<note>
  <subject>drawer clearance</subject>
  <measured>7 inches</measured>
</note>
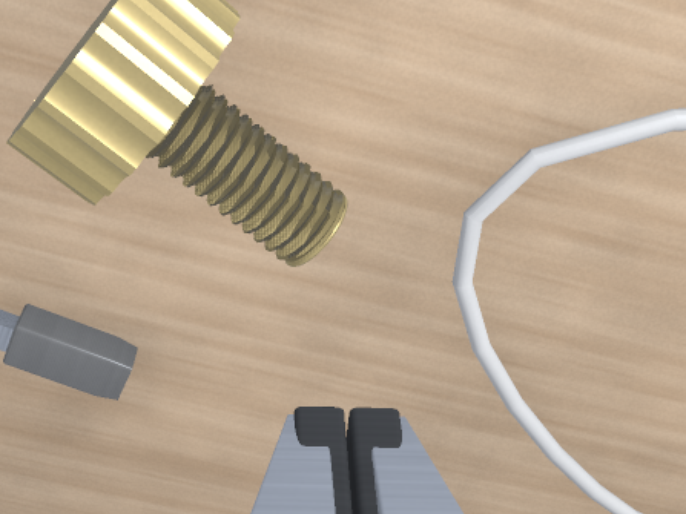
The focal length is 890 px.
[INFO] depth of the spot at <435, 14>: 7.6 inches
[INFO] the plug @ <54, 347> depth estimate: 8.7 inches
